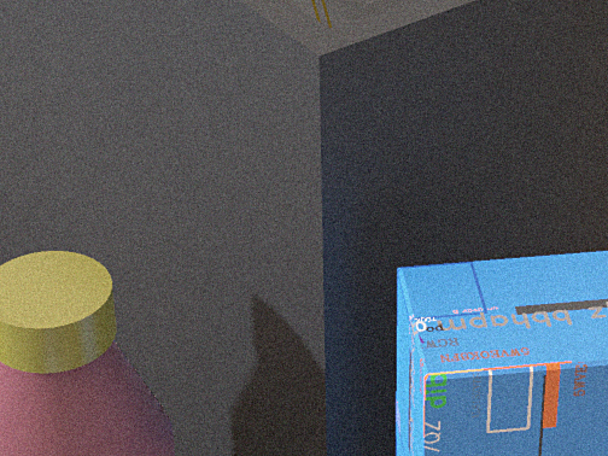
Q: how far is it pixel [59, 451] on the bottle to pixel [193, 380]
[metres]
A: Approximately 0.079 metres.
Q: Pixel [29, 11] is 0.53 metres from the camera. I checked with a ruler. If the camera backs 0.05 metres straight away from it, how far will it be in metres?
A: 0.58 metres.
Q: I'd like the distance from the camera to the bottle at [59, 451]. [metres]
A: Approximately 0.451 metres.
